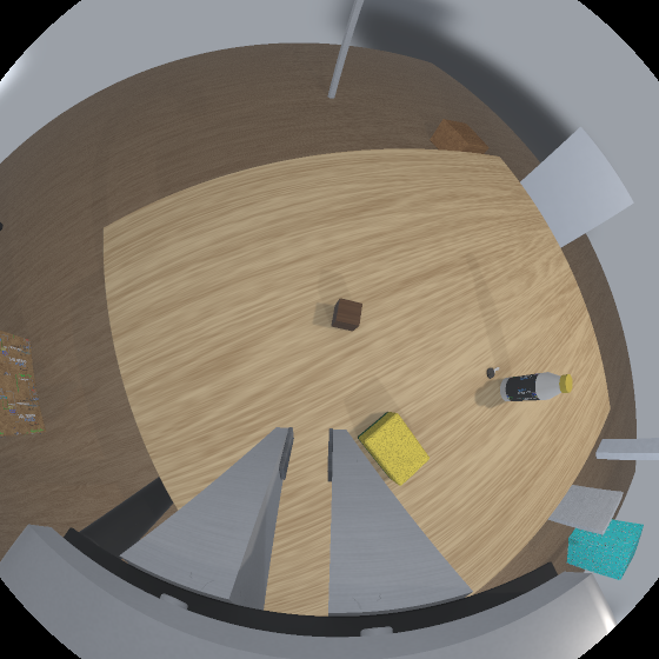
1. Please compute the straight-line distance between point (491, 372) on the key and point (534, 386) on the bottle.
Straight line: 9.4 cm.
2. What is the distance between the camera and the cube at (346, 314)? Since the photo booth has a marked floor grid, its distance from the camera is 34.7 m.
About 34.7 cm, going by the photo. Is 34.7 m a typo?
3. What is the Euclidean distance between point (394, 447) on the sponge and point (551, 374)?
I'd say 29.3 cm.
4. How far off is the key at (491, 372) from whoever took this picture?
Around 41.2 cm.
